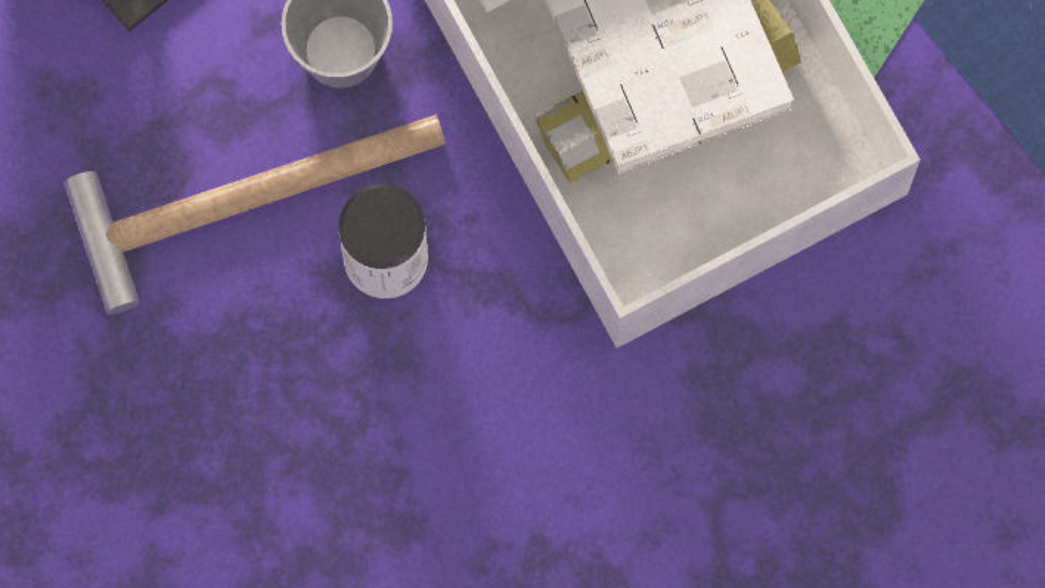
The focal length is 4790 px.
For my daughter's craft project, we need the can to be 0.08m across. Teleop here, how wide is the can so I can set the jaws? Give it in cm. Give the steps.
Distance from the camera ≈ 363.5 cm
Endpoints: (342, 246), (425, 236)
Size in the image = √((425 - 342)² + (246 - 236)²) = 84 px
Physical size = distance from the camera × size in the image / focal length = 363.5 × 84 / 4790 = 6.4 cm
